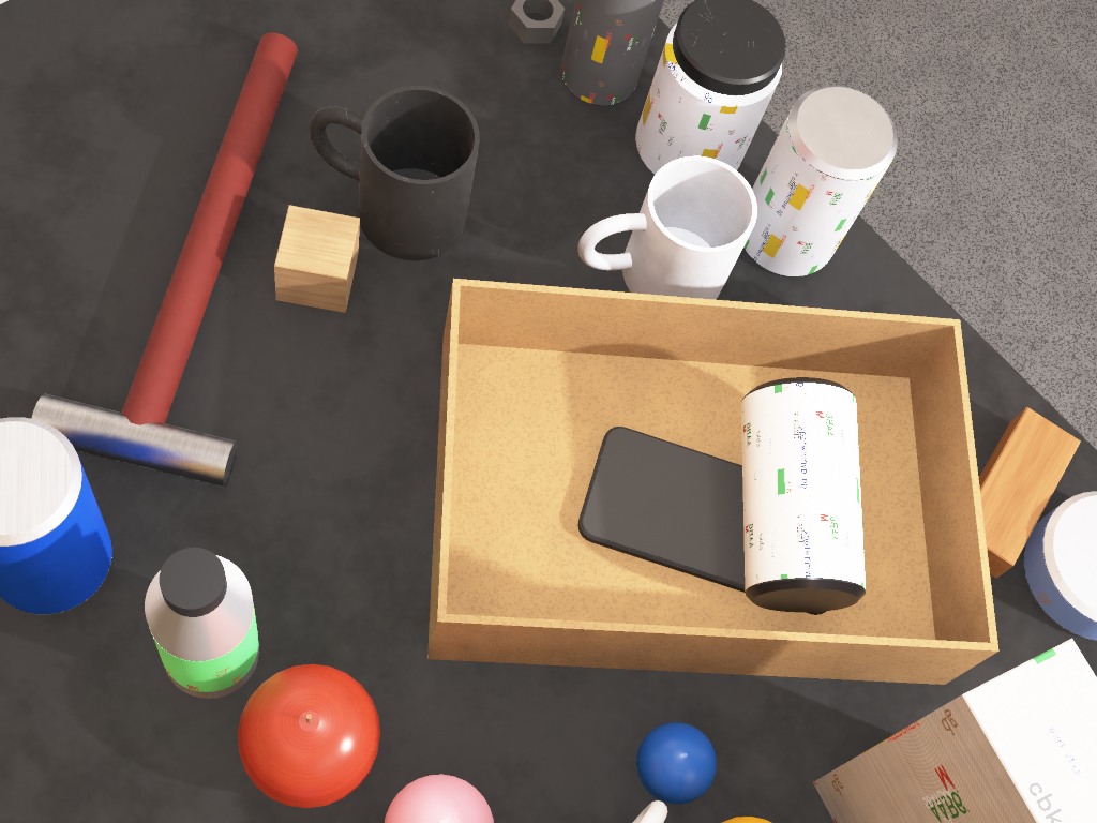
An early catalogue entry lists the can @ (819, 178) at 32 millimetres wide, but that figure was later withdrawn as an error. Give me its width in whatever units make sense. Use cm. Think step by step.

Distance from the camera ≈ 87.0 cm
Opposite edges: (769, 155), (861, 208)
Size in pixels = √((861 - 769)² + (208 - 155)²) = 106 px
Focal length ≈ 1460 px
True size = distance from the camera × size in pixels / focal length = 87.0 × 106 / 1460 = 6.3 cm
